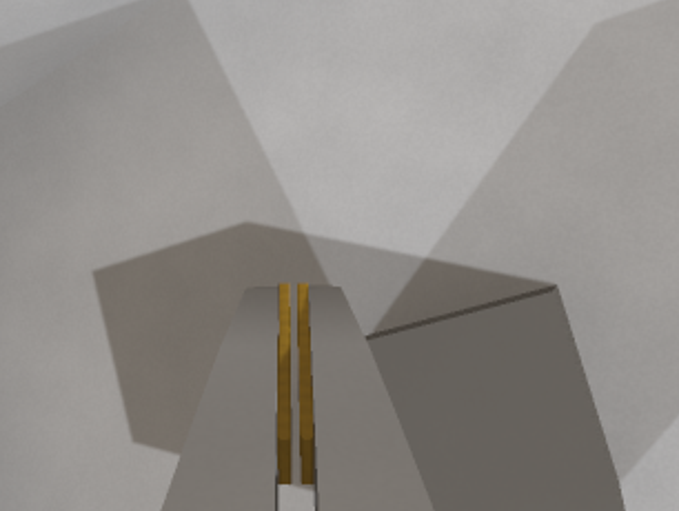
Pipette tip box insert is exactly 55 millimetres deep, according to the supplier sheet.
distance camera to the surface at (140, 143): 196 millimetres
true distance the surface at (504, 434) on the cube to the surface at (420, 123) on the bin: 70 millimetres
